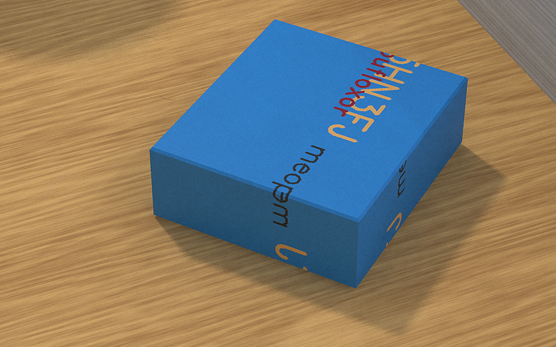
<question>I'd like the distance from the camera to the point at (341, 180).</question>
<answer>49.4cm</answer>
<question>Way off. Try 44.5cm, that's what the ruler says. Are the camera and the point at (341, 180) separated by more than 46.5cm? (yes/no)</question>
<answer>No</answer>
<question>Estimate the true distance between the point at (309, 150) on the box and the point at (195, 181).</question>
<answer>3.4cm</answer>
